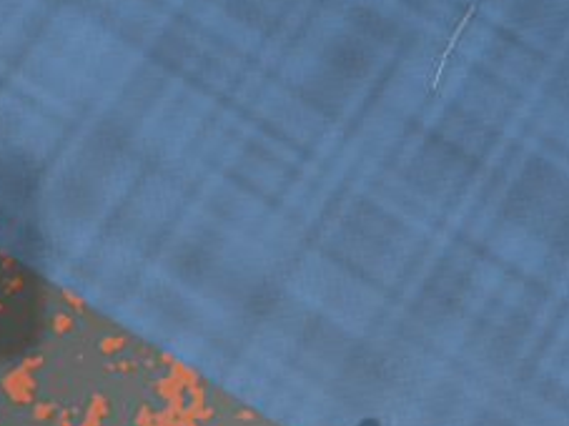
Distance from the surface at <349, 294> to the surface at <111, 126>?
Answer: 4.8 centimetres
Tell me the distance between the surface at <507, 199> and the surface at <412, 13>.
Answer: 3.6 centimetres
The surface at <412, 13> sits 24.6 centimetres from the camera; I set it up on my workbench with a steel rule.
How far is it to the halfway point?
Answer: 12.3 centimetres
